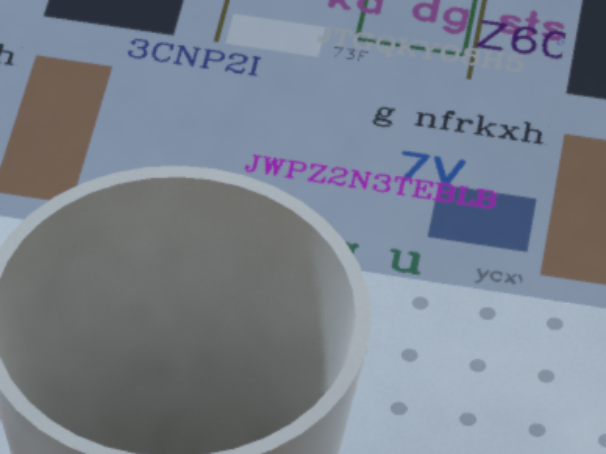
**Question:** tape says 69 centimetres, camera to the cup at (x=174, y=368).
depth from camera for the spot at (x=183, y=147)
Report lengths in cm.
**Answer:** 204.5 centimetres

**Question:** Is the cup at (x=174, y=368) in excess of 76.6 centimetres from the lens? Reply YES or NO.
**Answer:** NO

